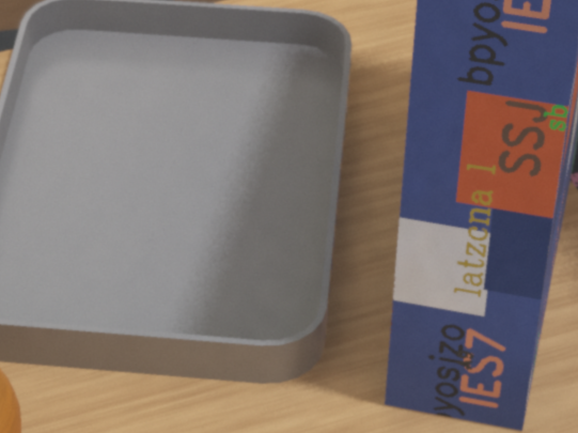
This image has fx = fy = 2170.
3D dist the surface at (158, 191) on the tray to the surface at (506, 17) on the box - 262 millimetres
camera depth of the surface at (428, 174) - 770 millimetres
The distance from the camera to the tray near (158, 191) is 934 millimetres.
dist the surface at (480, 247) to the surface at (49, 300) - 195 millimetres
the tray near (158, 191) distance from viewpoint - 934 millimetres
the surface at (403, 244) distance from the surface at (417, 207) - 19 millimetres
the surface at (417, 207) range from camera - 778 millimetres
